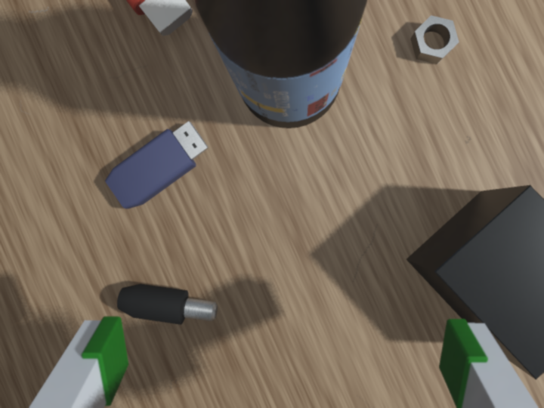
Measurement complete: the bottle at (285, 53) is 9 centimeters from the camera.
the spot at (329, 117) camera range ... 16 centimeters.
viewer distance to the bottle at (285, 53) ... 9 centimeters.
